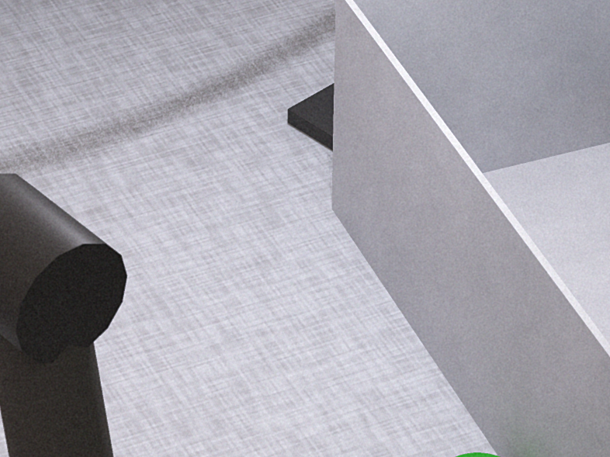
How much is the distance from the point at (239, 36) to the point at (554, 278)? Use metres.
About 0.54m.

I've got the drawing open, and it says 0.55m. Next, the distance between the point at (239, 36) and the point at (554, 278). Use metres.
0.55m.

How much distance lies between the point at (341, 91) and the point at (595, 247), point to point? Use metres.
About 0.2m.

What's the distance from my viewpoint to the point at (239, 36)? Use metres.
About 2.18m.

